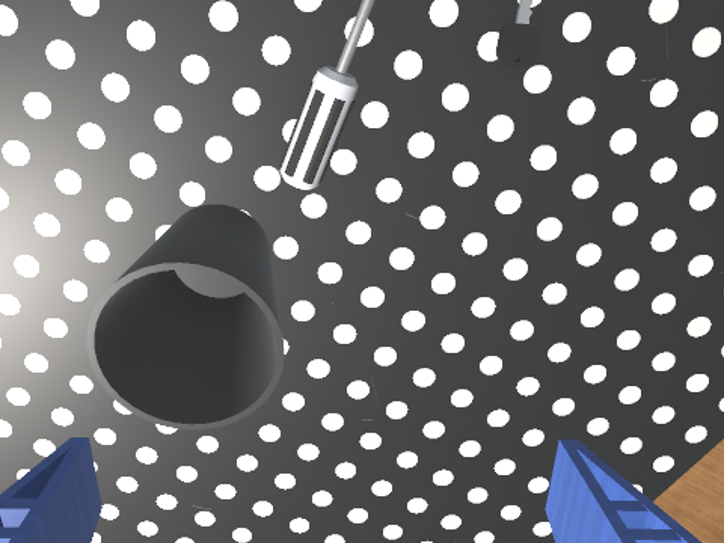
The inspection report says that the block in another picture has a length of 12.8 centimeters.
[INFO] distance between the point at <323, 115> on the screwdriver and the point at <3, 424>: 27.3 centimeters
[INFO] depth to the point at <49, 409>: 39.3 centimeters
